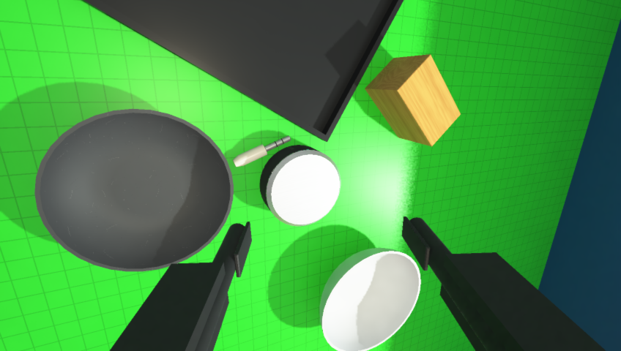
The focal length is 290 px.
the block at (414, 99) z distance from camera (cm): 30.1
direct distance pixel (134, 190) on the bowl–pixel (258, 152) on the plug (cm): 11.8
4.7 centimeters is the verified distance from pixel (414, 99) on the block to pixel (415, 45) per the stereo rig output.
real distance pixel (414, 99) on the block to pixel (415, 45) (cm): 4.7
